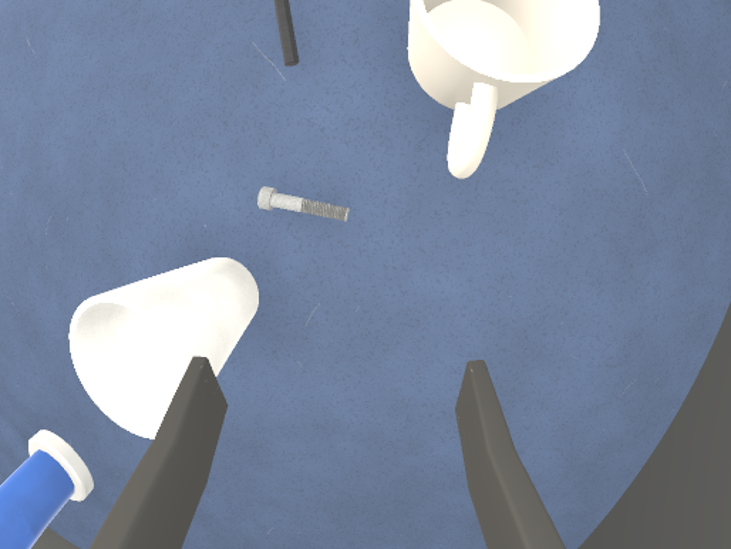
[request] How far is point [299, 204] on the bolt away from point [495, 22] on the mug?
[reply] 149 mm
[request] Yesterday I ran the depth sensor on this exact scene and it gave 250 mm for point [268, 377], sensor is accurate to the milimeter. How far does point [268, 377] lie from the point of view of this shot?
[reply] 250 mm
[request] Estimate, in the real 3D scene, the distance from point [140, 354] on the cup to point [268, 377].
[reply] 93 mm
